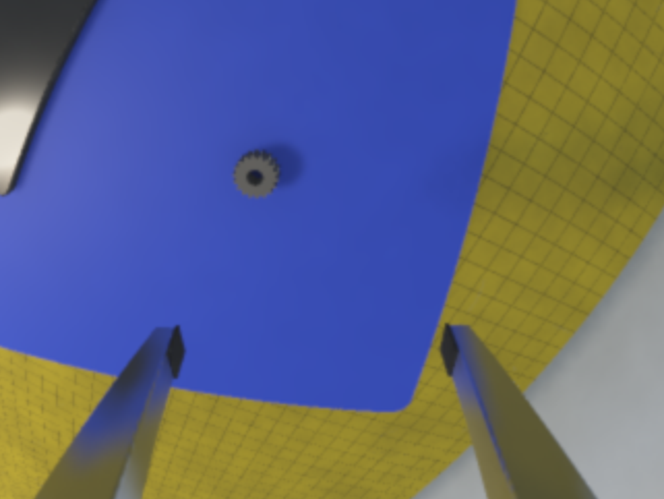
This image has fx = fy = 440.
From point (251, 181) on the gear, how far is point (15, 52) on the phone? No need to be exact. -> 0.16 m.
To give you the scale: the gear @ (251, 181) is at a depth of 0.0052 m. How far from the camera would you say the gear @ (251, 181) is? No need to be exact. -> I think there's been a mix-up: it looks like 0.23 m, not 0.0052 m.
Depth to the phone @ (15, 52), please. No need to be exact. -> 0.19 m.
